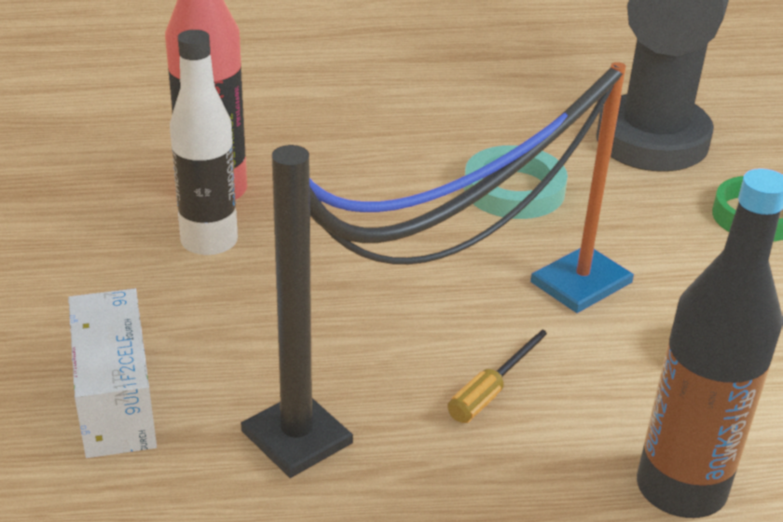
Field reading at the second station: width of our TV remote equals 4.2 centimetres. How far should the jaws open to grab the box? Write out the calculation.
Distance from the camera ≈ 101.1 cm
Opposite edges: (74, 377), (145, 368)
Apparent span = √((145 − 74)² + (377 − 368)²) = 72 px
Focal length ≈ 1210 px
True span = distance from the camera × apparent span / focal length = 101.1 × 72 / 1210 = 6.0 cm
